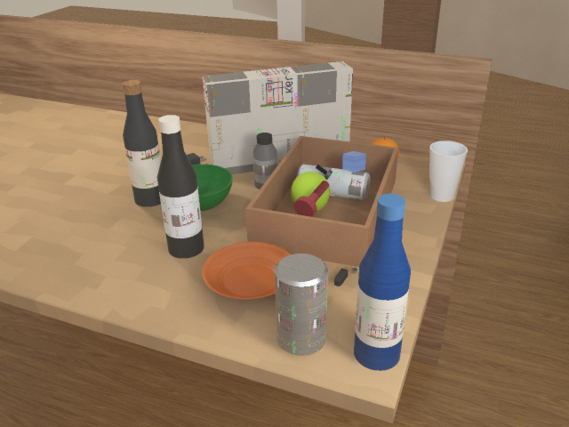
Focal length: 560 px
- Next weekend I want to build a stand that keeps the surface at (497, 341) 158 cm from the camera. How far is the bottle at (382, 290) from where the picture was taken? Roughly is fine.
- 64 cm
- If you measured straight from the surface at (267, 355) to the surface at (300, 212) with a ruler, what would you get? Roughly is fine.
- 28 cm
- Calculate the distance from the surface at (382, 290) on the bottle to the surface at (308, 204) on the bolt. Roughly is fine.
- 30 cm
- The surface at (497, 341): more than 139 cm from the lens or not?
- yes
